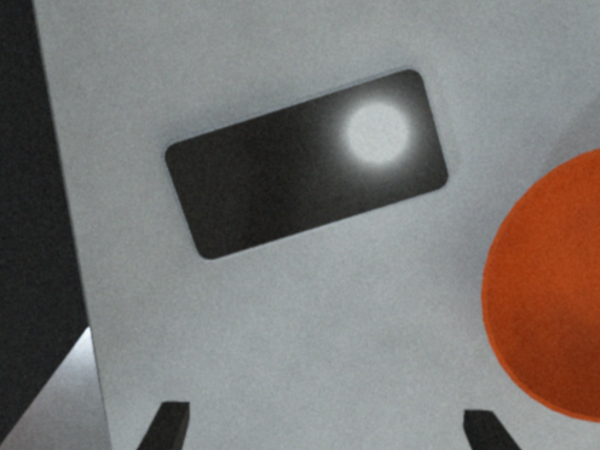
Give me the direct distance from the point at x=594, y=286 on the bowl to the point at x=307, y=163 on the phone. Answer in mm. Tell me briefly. My estimate is 182 millimeters.
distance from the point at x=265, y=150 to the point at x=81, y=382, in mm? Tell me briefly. I'd say 976 millimeters.
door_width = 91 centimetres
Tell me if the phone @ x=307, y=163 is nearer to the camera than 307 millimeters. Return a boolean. false
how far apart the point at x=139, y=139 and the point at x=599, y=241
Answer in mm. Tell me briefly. Estimated: 267 millimeters.
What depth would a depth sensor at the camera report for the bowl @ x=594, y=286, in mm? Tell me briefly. 395 millimeters or so.
